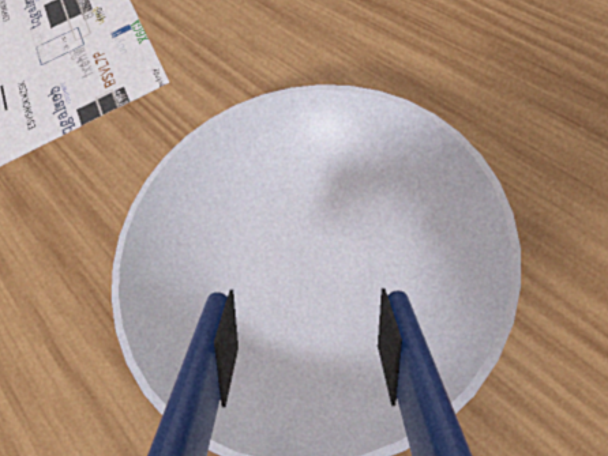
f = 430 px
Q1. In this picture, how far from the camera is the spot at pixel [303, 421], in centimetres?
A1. 15.8

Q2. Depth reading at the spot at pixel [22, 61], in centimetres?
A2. 30.2

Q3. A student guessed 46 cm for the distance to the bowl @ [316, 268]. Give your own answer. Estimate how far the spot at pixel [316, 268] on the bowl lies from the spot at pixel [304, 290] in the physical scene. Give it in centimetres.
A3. 1.2

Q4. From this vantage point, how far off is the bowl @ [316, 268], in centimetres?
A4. 19.7

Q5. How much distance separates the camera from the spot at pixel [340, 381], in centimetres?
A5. 17.1

